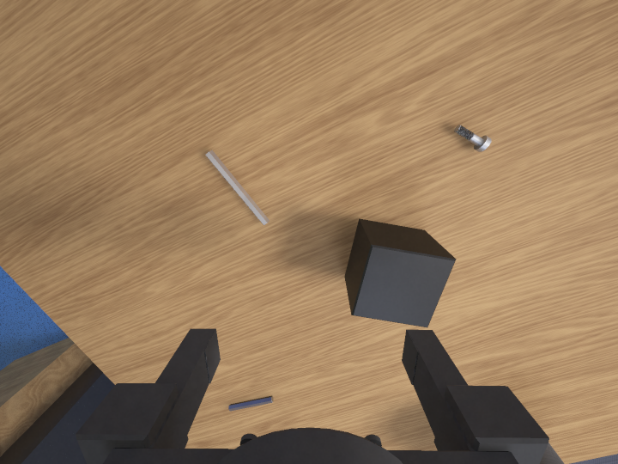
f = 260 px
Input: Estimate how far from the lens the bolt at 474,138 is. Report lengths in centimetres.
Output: Roughly 19.2 cm.
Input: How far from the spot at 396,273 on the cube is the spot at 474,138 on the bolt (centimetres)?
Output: Roughly 11.6 cm.
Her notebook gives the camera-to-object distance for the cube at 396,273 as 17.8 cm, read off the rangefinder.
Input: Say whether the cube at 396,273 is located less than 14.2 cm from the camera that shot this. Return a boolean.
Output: false
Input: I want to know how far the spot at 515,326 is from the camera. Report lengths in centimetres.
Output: 26 cm from the camera.
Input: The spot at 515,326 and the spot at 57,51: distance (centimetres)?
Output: It comes to 45.5 cm.
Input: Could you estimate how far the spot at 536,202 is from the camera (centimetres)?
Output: 21.5 cm from the camera.
